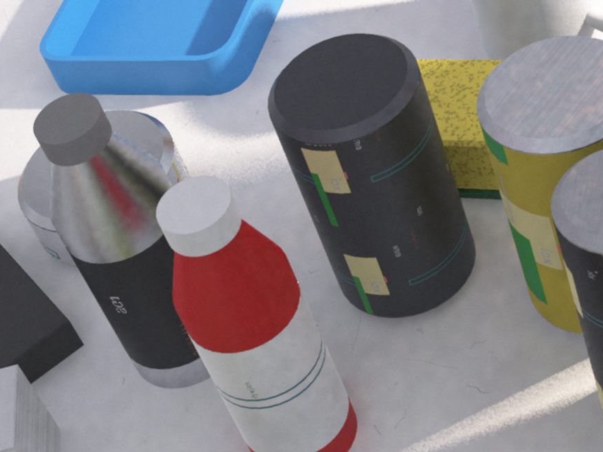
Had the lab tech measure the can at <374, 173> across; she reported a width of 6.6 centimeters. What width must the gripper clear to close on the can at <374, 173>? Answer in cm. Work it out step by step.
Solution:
Physical size ≈ 6.6 cm (as stated)
No estimate is needed, so the answer is 6.6 cm.
